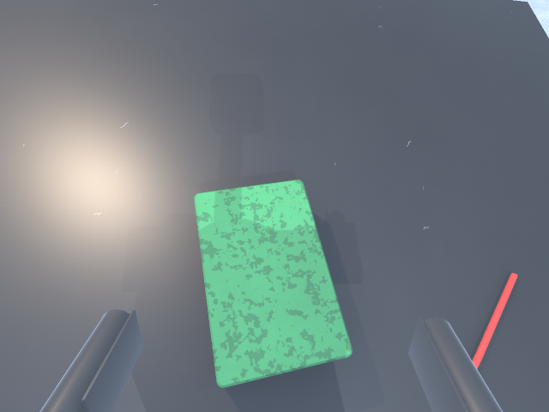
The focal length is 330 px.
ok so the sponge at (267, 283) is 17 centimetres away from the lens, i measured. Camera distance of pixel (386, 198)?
about 23.4 centimetres
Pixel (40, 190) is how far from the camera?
about 21.1 centimetres
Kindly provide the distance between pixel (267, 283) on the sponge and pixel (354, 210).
about 9.1 centimetres
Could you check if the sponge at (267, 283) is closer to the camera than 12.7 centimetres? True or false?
false
